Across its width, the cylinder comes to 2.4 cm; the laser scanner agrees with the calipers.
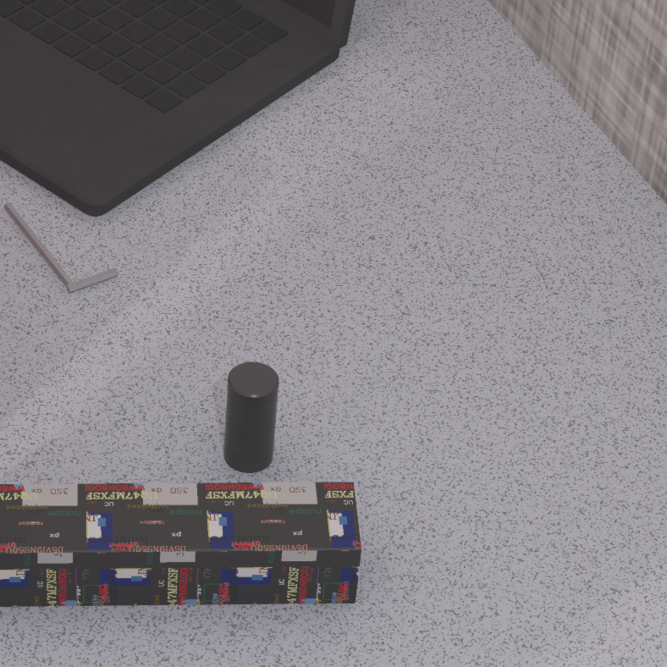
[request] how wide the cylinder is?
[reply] 2.4 cm
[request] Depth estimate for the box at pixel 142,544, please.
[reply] 114.2 cm
